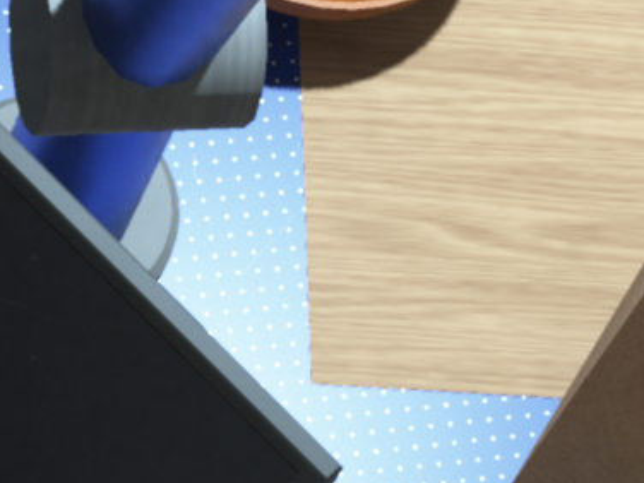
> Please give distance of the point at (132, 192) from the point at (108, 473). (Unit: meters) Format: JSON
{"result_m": 0.39}
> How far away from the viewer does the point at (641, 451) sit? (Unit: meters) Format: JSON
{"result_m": 2.25}
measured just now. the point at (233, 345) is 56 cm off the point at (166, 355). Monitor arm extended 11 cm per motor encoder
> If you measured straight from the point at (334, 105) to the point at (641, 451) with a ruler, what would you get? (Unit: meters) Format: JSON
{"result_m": 0.23}
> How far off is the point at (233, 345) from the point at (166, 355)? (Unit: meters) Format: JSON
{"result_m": 0.56}
